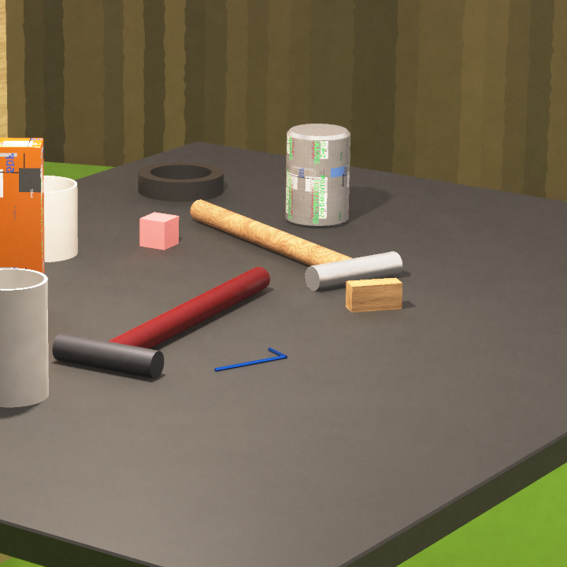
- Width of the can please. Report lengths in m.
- 0.07 m
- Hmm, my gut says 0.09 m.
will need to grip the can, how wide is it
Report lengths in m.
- 0.07 m
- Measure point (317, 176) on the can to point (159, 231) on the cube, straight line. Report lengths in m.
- 0.21 m
